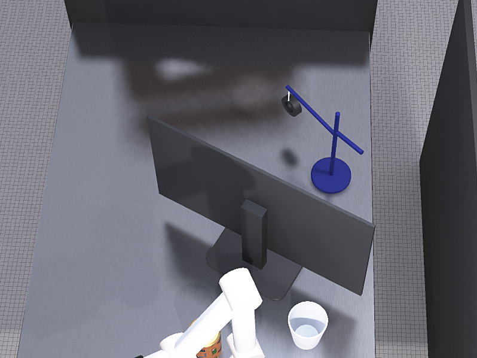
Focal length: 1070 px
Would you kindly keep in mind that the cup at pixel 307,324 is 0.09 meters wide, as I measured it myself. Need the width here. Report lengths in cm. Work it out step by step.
Physical size ≈ 9.0 cm (as stated)
No estimate is needed, so the answer is 9.0 cm.
